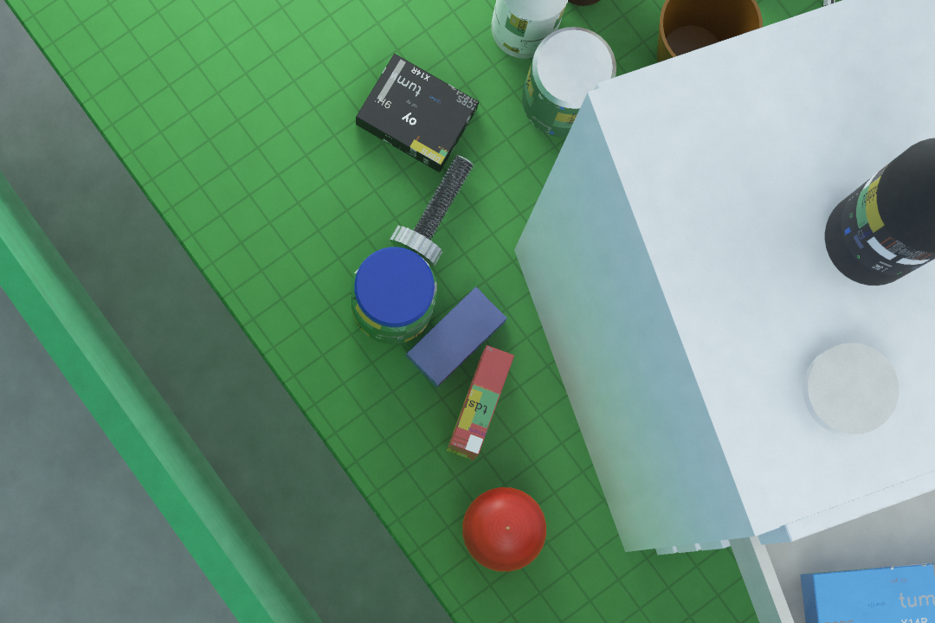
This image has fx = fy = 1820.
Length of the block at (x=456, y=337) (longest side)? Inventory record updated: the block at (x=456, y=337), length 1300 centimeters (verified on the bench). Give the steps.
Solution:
1300 centimeters can't be right, so I'll go by the picture.
Depth ~ 164.4 cm
Edge pixels: (421, 371), (491, 303)
Apparent size = sqrt((491 - 421)**2 + (371 - 303)**2) = 98 px
True size = depth * apparent size / focal length = 164.4 * 98 / 1820 = 8.9 cm
